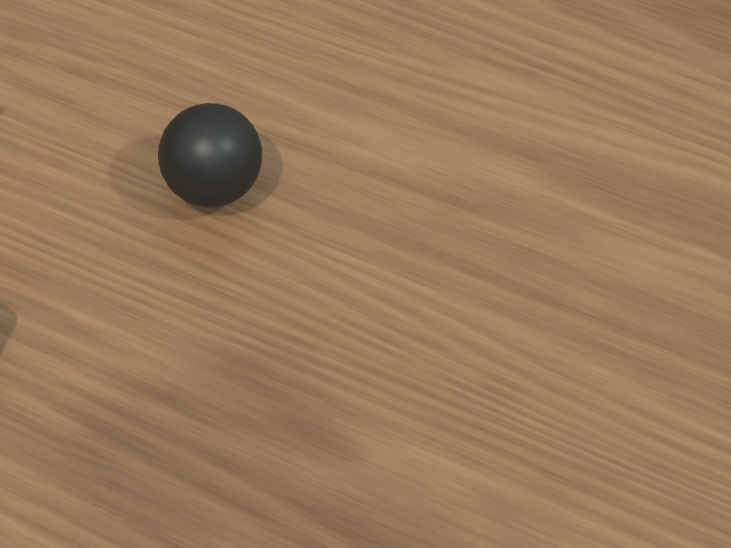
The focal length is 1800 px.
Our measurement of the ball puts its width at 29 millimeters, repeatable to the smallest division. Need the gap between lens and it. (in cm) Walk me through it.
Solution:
Physical size: about 2.9 cm, as given
Opposite edges: (158, 155), (261, 155)
Apparent size = 261 - 158 = 103 px
Depth = focal length * physical size / apparent size = 1800 * 2.9 / 103 = 50.7 cm
